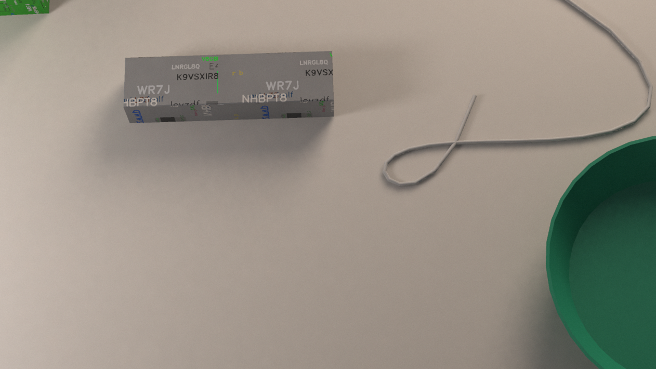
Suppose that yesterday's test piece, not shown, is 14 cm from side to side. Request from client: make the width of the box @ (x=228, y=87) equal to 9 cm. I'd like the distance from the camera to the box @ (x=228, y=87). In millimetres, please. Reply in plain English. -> 1065 millimetres or so.
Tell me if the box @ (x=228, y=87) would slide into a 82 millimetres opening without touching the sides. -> yes
